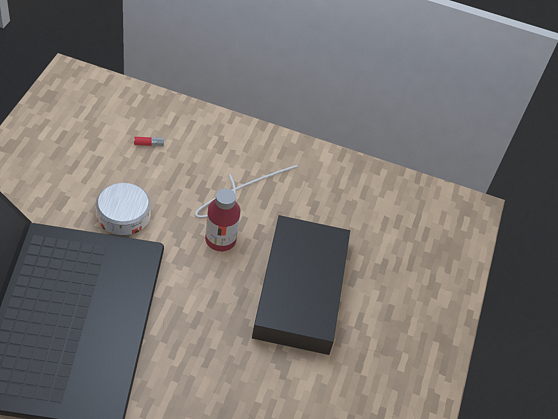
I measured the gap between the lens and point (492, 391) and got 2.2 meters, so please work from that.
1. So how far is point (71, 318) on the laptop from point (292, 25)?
0.78 meters
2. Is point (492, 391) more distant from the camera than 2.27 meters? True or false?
False
